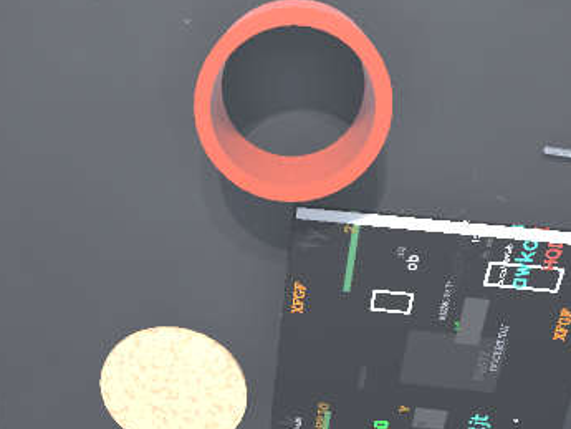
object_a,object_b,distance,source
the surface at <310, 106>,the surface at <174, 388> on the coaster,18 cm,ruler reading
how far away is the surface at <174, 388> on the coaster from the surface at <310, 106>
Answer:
18 cm
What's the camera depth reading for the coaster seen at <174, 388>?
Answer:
34.9 cm
